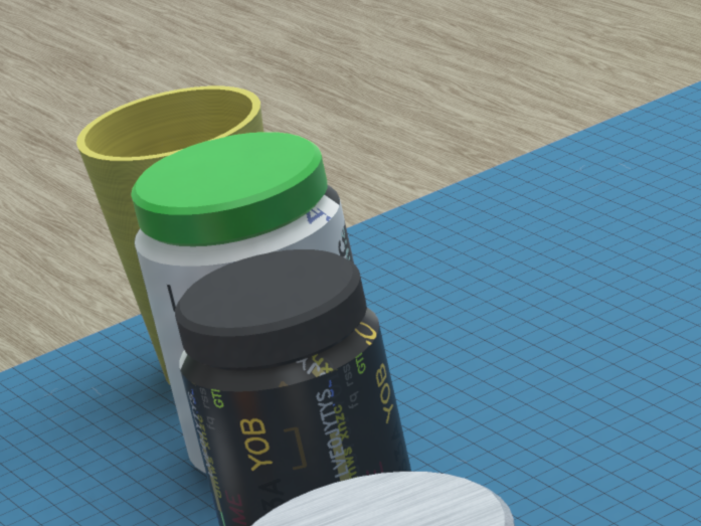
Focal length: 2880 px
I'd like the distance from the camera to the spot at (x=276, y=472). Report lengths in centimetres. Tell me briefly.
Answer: Roughly 91.1 centimetres from the viewpoint.
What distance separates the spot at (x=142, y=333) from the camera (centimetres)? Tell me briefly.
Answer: Estimated at 117.5 centimetres.
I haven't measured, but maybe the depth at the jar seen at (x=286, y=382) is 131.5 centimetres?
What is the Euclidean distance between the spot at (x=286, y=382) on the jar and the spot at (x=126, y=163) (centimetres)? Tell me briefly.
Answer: Somewhere around 19.2 centimetres.
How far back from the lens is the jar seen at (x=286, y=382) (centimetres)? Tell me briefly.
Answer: It's 89.9 centimetres away.
